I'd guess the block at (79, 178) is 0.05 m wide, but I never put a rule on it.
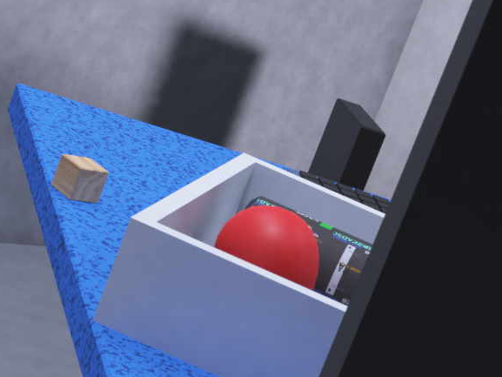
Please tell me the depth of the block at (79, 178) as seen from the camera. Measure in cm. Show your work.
True size ≈ 3.8 cm
Opposite edges: (56, 170), (102, 187)
Size in pixels = √((102 − 56)² + (187 − 170)²) = 49 px
Focal length ≈ 1880 px
Distance from the camera = focal length × true size ÷ size in pixels = 1880 × 3.8 ÷ 49 = 145.8 cm
